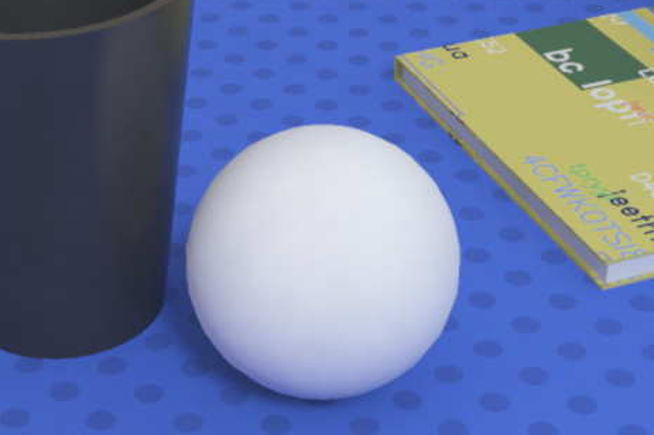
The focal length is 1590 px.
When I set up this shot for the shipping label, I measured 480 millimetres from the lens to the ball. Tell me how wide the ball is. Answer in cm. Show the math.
Depth = 48.0 cm (as stated)
Endpoints: (187, 261), (458, 261)
Size in pixels = 458 - 187 = 271 px
Actual size = depth · size in pixels / focal length = 48.0 · 271 / 1590 = 8.2 cm
